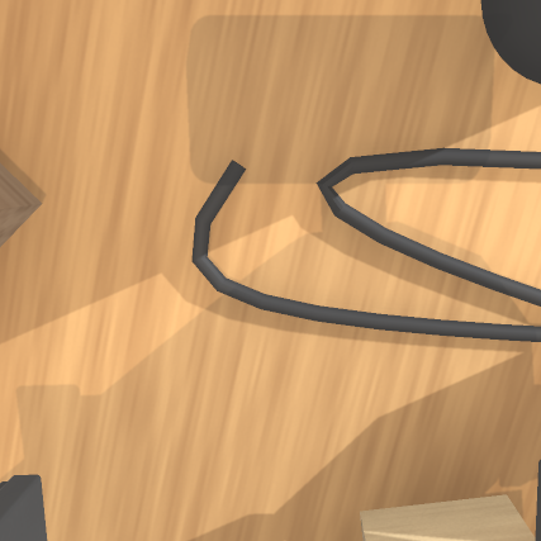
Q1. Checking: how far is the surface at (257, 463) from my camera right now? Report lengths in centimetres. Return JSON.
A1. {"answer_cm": 14.3}

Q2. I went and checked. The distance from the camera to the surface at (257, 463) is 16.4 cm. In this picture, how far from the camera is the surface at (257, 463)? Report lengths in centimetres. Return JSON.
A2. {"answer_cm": 16.4}

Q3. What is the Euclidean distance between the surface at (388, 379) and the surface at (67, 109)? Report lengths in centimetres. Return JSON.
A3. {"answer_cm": 11.4}

